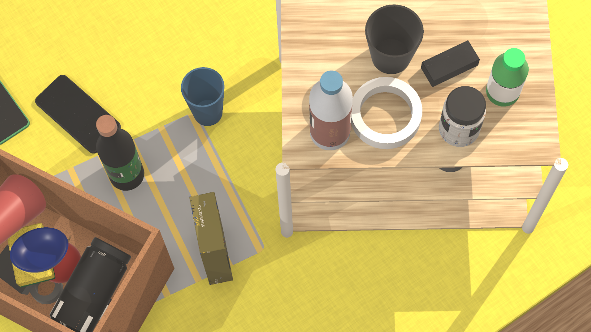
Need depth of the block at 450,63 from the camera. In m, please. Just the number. 1.9
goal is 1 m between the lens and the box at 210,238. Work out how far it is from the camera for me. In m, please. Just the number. 2
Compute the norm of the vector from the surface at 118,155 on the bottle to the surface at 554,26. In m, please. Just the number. 0.8
